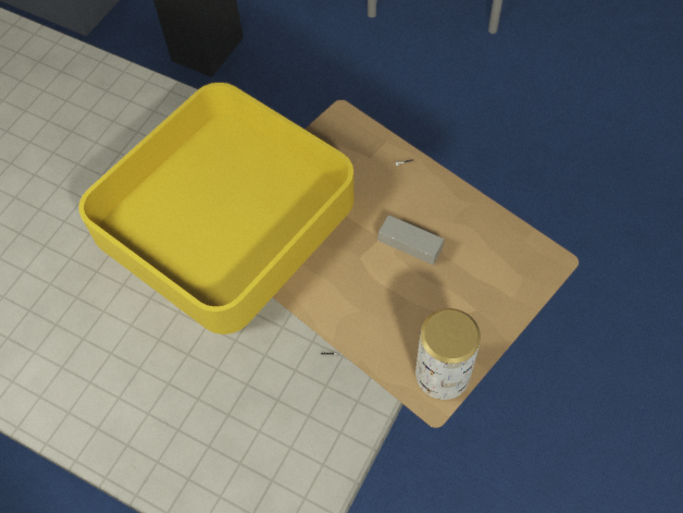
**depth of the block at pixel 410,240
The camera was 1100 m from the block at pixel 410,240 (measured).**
1100 m can't be right. It looks like about 1087 mm.

